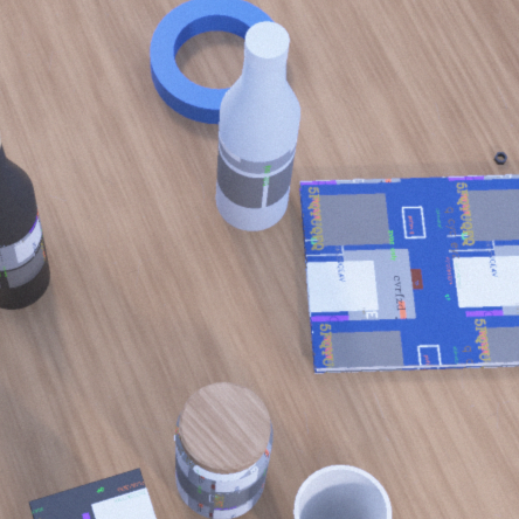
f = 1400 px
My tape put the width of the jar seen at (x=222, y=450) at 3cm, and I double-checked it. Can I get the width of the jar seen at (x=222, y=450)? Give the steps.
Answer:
True size ~ 3.0 cm (given)
No estimate is needed, so the answer is 3.0 cm.
